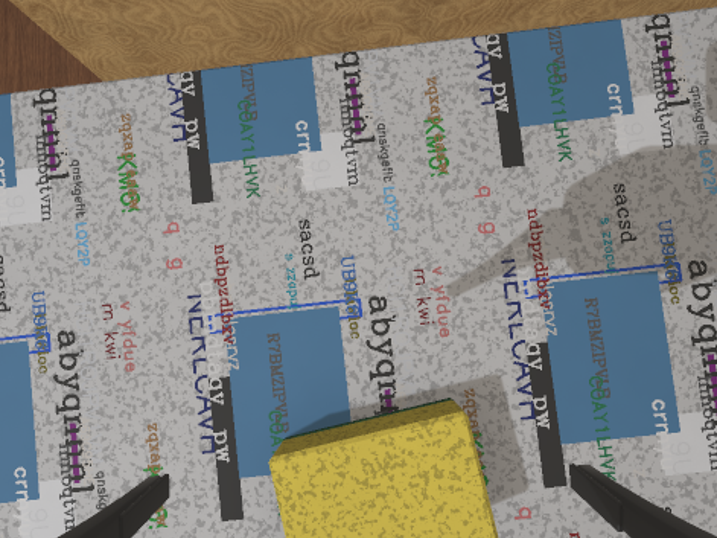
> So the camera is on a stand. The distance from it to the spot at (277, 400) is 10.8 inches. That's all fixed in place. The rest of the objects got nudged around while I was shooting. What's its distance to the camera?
10.8 inches.
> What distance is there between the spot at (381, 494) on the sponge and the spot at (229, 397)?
4.2 inches.
